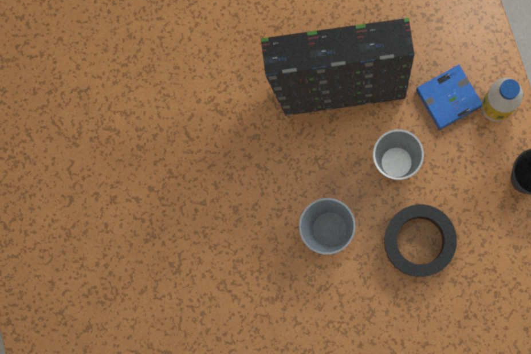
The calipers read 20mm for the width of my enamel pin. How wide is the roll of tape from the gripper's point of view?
About 115mm across.
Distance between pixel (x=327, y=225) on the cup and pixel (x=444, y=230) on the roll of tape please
Somewhere around 193mm.
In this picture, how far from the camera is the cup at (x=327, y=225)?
1409mm or so.
